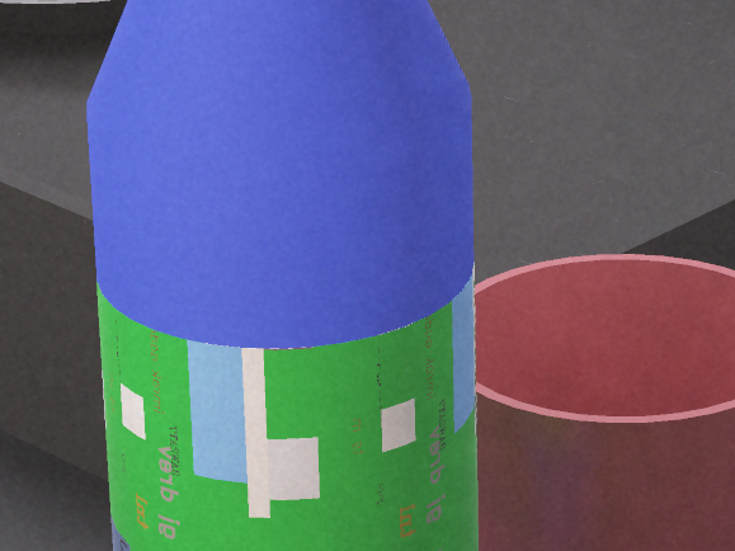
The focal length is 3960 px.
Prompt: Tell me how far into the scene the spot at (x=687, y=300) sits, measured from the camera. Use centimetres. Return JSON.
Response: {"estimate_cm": 94.3}

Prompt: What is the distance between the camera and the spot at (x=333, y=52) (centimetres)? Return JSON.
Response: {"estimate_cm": 74.8}

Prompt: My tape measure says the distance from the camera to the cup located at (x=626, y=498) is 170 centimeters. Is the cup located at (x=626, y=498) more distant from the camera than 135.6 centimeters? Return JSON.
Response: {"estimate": true}

